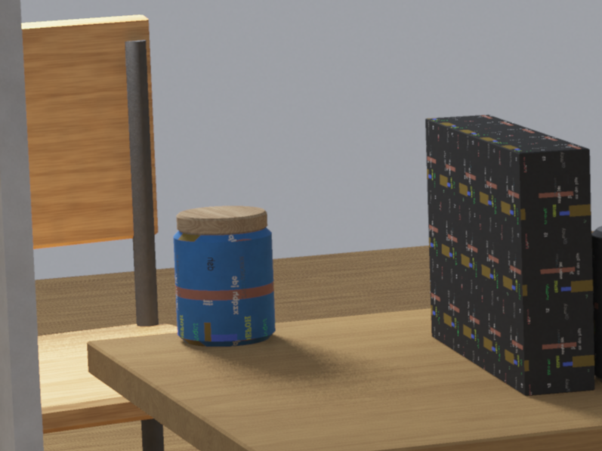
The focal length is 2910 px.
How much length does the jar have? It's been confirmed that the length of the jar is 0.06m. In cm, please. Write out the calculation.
True span: about 6.0 cm (as stated)
Answer: 6.0 cm
